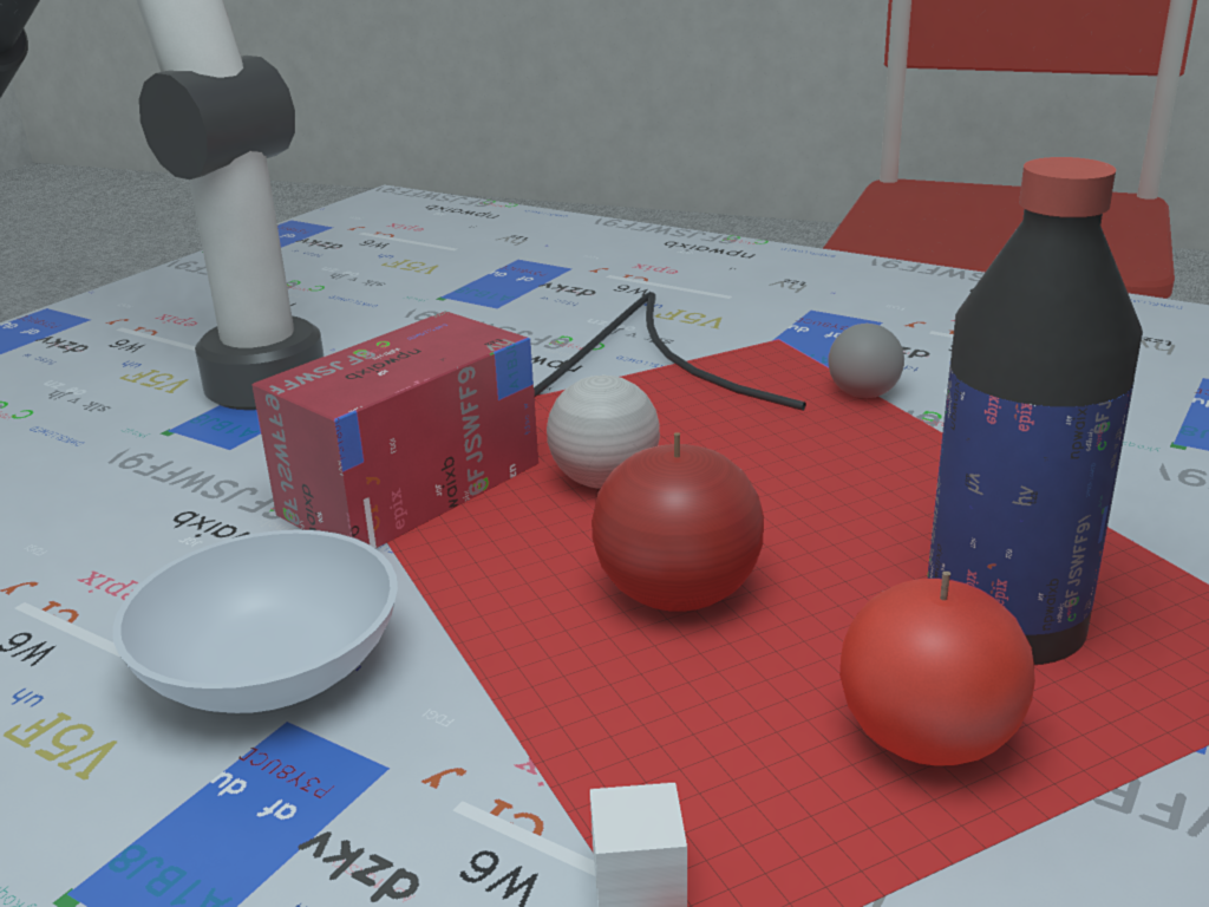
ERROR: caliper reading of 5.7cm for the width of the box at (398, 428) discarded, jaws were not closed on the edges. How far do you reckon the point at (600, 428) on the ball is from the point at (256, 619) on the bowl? 18cm
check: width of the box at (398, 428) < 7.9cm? No
